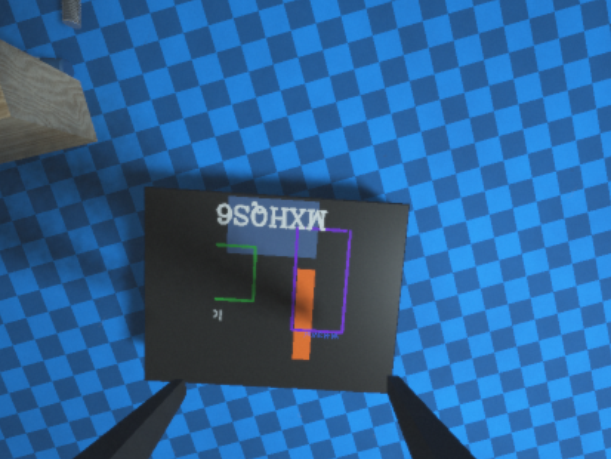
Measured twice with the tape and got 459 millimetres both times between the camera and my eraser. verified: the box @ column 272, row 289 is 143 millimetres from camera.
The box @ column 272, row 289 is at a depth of 143 millimetres.
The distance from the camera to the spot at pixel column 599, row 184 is 164 millimetres.
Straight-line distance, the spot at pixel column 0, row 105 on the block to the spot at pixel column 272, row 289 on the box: 133 millimetres.
